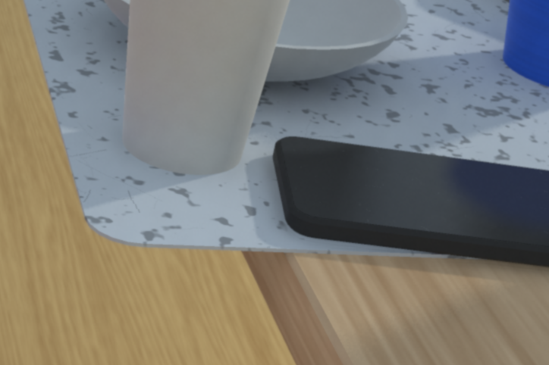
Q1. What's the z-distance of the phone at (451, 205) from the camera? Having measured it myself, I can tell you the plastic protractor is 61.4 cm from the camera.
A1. about 52.9 cm

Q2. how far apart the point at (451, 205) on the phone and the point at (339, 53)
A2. about 9.4 cm

